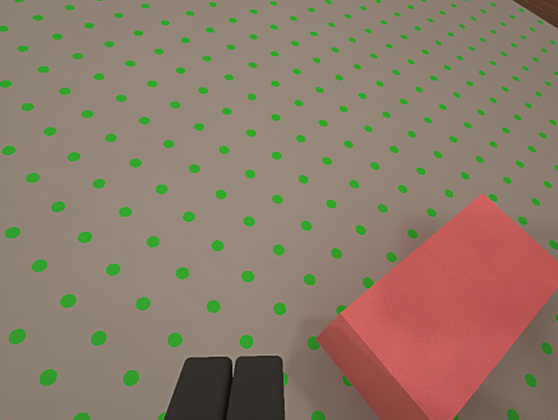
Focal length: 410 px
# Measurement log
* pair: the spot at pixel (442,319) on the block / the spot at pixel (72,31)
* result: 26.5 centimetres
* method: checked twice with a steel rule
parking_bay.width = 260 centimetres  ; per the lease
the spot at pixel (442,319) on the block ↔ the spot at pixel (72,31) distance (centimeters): 26.5
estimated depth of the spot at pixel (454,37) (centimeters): 33.7
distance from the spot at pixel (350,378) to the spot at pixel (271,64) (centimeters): 20.1
